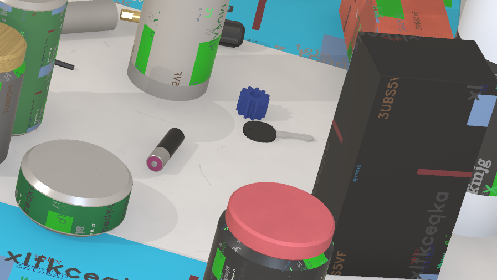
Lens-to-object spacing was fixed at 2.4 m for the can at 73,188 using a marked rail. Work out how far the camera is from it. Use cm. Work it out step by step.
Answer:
Depth ≈ 240.0 cm (your figure)
No estimate is needed, so the answer is 240.0 cm.
